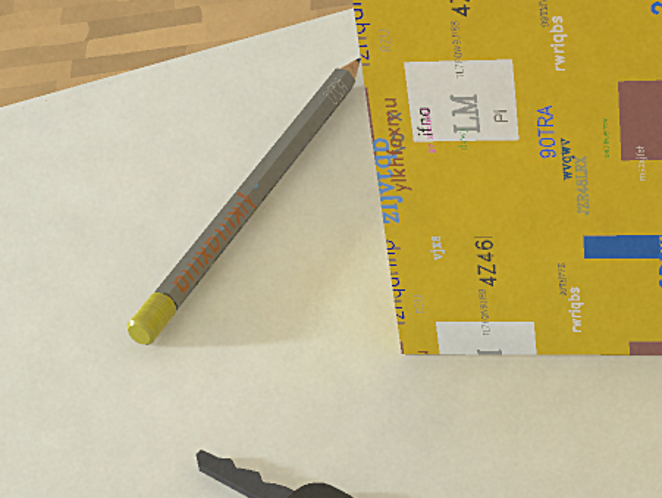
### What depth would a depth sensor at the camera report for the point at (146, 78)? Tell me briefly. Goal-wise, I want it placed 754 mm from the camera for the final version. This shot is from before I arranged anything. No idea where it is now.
Estimated at 661 mm.

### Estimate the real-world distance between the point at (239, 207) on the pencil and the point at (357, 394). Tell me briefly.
Straight line: 86 mm.

